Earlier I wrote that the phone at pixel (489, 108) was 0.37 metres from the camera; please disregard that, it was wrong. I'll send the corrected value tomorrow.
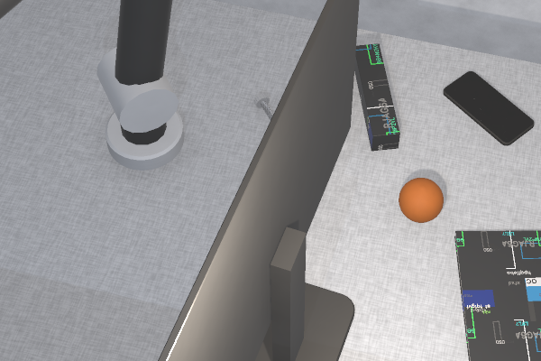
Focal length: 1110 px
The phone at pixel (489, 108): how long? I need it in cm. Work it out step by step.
Distance ≈ 180.1 cm
Edge pixels: (456, 80), (521, 135)
Apparent span = √((521 − 456)² + (135 − 80)²) = 85 px
True span = distance × apparent span ÷ focal length = 180.1 × 85 ÷ 1110 = 13.8 cm
